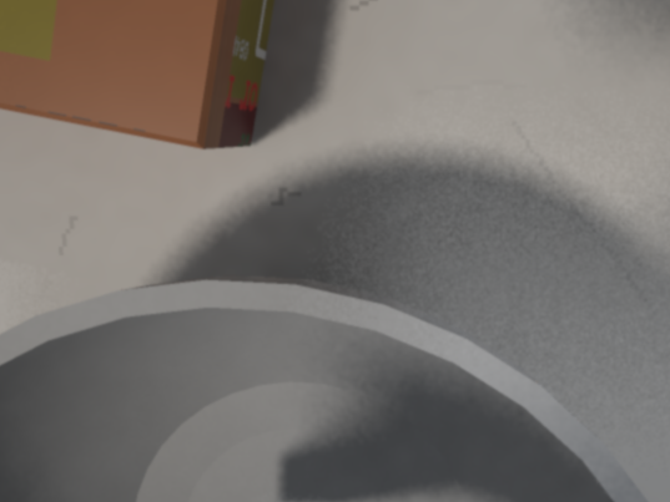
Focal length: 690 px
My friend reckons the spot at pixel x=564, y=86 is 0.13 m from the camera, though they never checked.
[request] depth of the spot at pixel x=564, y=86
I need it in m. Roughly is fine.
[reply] 0.11 m
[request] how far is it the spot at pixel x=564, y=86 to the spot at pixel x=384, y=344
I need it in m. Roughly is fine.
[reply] 0.05 m
